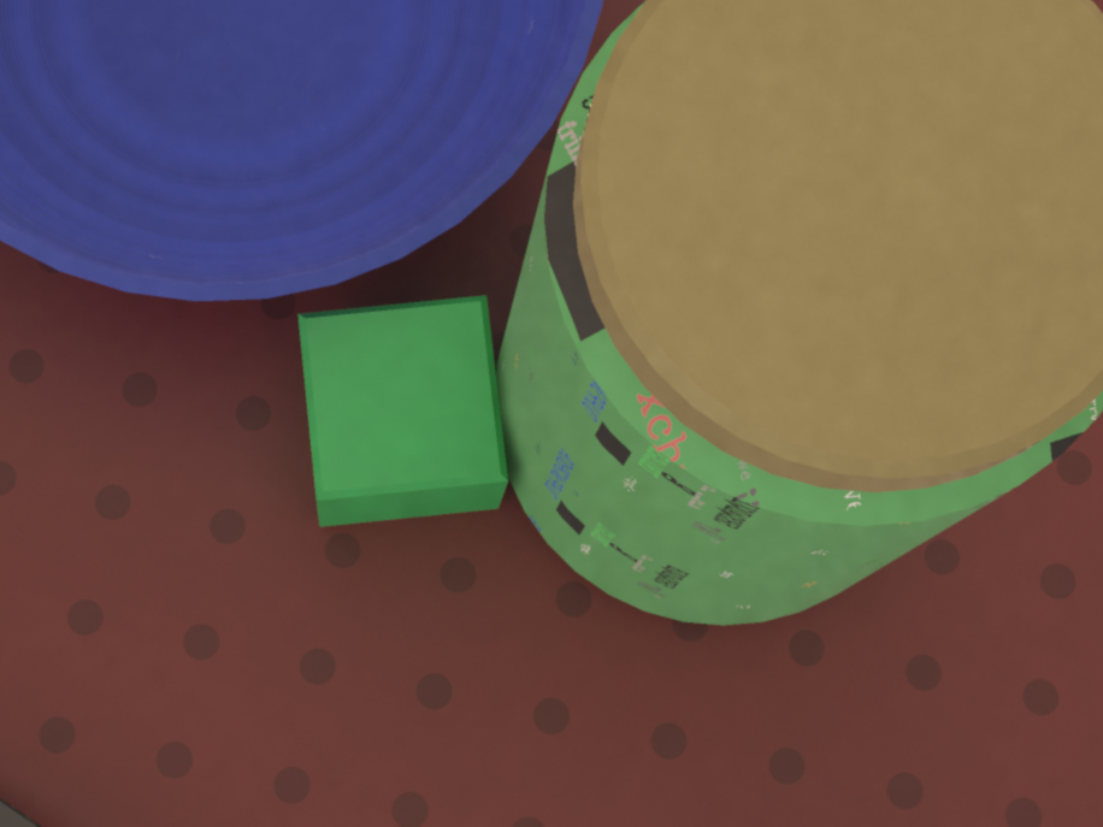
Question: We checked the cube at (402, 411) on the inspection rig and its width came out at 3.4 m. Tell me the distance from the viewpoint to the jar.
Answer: 30.2 cm

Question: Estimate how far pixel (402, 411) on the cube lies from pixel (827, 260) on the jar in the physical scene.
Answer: 13 cm

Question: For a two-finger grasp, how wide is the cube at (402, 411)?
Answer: Roughly 3.4 cm. The 3.4 m figure must have the wrong number or unit.

